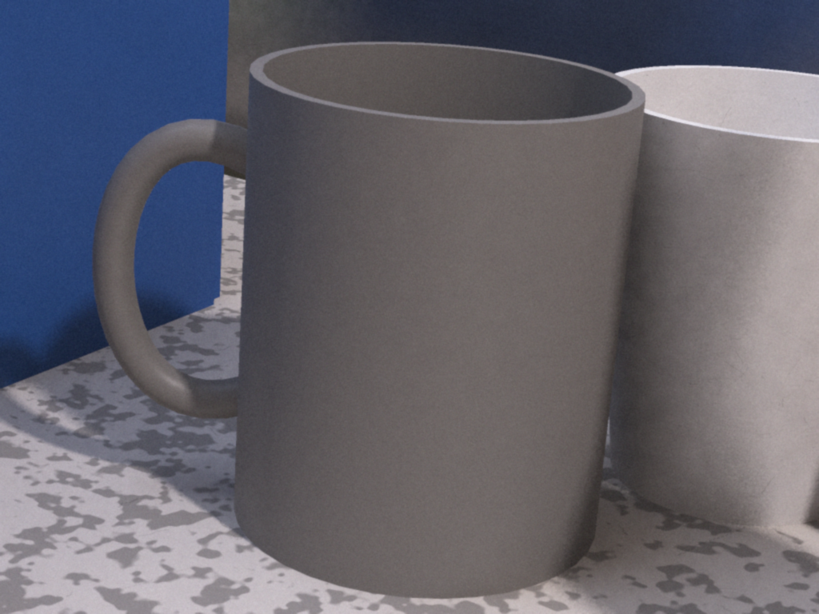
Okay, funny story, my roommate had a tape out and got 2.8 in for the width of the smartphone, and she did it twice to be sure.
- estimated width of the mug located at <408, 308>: 5 in
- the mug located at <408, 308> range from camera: 13.8 in
